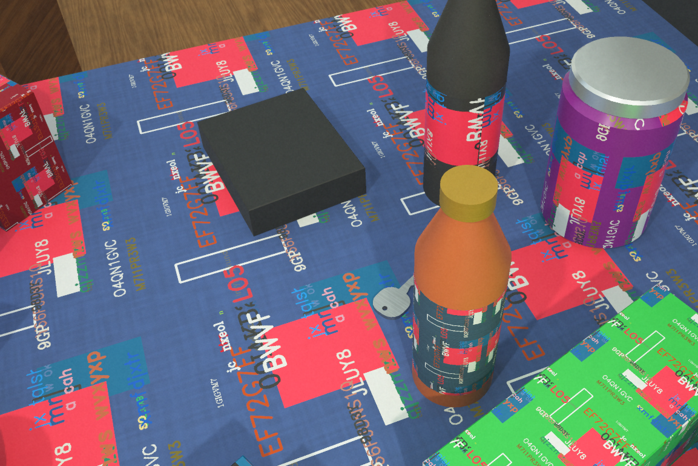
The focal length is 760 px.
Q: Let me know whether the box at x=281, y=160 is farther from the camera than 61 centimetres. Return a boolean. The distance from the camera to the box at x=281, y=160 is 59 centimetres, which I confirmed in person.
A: false
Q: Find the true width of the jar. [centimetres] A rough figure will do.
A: 8 centimetres
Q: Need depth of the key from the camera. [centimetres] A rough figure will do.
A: 53 centimetres from the camera.
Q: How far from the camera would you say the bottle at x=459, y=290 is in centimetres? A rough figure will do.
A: 39 centimetres.
